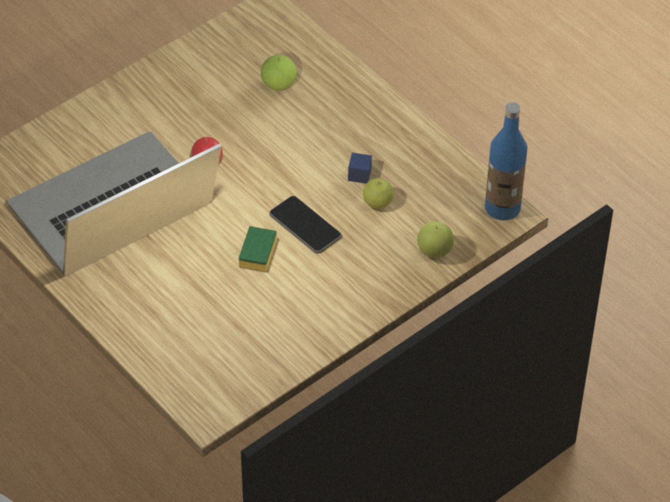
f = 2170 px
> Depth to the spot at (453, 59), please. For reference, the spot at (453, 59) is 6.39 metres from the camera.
The depth is 6.39 metres.
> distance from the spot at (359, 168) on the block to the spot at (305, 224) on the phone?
0.19 metres
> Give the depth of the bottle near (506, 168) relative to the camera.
4.89 metres from the camera.
